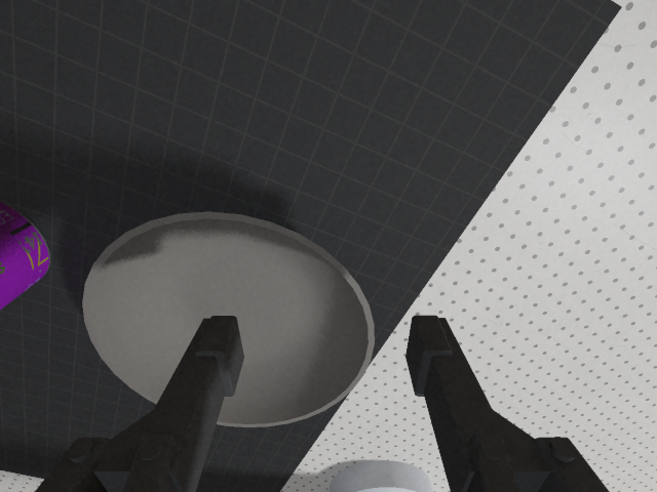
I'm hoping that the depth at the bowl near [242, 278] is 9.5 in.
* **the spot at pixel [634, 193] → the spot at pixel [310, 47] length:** 6.5 in
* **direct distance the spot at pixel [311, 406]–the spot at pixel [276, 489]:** 6.4 in
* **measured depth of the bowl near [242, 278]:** 7 in
